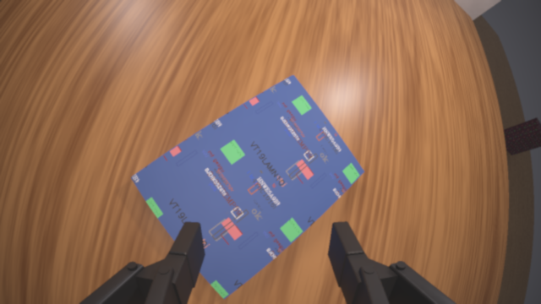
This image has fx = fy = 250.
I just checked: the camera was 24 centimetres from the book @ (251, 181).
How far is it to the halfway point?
Going by the figure you gave, it's 12 centimetres.
